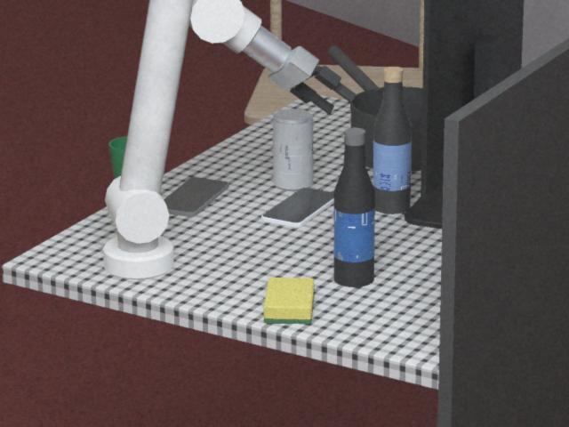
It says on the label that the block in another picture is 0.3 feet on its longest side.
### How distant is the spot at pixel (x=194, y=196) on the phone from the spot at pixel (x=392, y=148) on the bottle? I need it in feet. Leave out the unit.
1.1

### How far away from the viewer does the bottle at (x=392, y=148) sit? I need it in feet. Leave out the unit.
10.6

